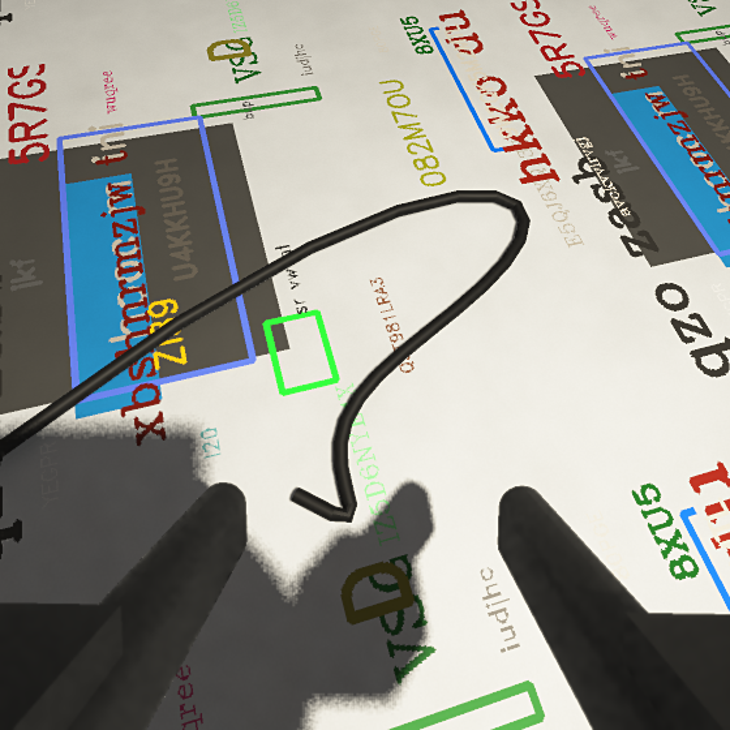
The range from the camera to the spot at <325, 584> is 18.8 centimeters.
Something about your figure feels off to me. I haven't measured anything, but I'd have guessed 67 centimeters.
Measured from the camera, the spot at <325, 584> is 18.8 centimeters away.
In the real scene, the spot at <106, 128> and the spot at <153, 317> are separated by 11.9 centimeters, point to point.
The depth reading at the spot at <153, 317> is 23.1 centimeters.
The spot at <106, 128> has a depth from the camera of 27.7 centimeters.
